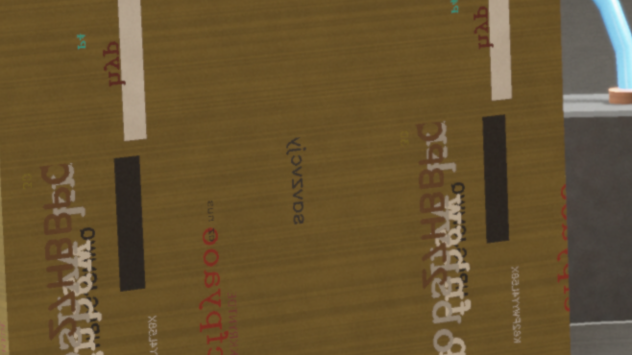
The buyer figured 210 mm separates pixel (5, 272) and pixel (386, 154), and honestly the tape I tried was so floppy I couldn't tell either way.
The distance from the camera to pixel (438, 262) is 1132 mm.
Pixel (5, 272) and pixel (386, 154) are 128 mm apart.
